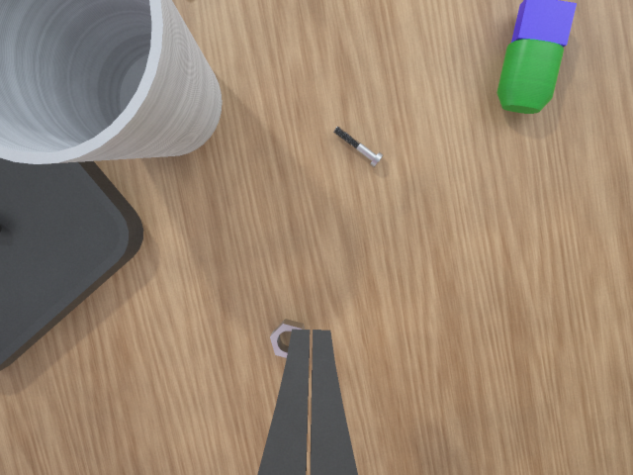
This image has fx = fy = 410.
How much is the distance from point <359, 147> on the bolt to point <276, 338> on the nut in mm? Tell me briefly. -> Straight-line distance, point <359, 147> on the bolt to point <276, 338> on the nut: 98 millimetres.
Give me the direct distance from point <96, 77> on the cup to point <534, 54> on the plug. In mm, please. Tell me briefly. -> Between point <96, 77> on the cup and point <534, 54> on the plug, the distance is 187 millimetres.
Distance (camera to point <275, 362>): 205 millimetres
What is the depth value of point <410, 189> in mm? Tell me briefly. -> The distance from the camera to point <410, 189> is 192 millimetres.
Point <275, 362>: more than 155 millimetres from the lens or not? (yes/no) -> yes
